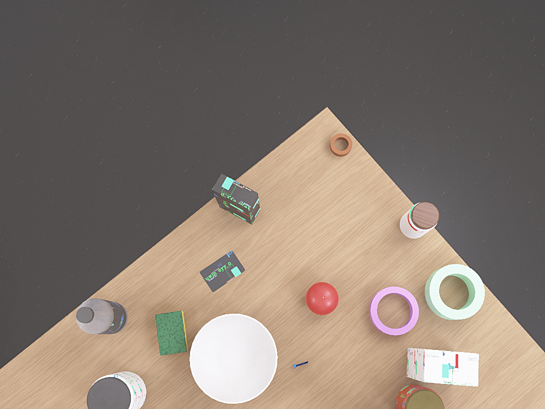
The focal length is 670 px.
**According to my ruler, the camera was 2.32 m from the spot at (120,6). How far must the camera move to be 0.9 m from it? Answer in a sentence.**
That would be 1.42 m.

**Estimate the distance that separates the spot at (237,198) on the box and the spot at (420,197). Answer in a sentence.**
As the crow flies, the spot at (237,198) on the box to the spot at (420,197) is 1.15 m.

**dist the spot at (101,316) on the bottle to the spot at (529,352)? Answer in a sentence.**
A straight line from the spot at (101,316) on the bottle to the spot at (529,352) would be 0.79 m long.

